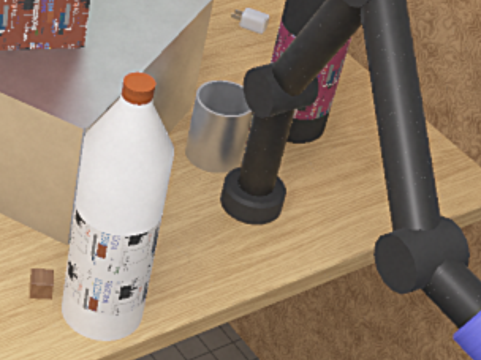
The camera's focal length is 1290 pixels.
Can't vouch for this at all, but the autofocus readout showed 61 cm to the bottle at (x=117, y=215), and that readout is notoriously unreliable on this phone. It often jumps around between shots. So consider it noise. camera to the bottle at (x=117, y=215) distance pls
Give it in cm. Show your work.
Real span: about 8.5 cm
Edge pixels: (76, 198), (161, 214)
Span in the image = sqrt((161 - 76)^2 + (214 - 198)^2) = 86 px
Depth = focal length * real span / span in the image = 1290 * 8.5 / 86 = 127.5 cm
